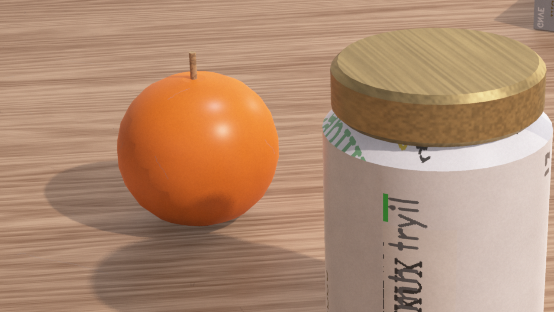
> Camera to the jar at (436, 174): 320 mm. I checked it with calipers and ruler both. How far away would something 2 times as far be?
640 mm
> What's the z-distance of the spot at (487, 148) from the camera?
around 323 mm
